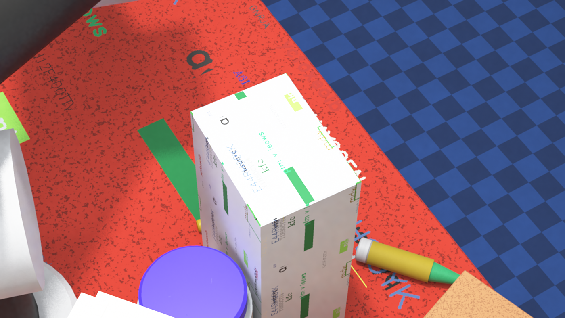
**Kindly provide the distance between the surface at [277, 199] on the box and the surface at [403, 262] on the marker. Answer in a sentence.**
It comes to 185 millimetres.

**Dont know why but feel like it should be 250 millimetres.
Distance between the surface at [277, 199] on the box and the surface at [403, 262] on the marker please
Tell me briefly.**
~185 millimetres

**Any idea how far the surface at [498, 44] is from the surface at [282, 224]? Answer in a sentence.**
I'd say 1268 millimetres.

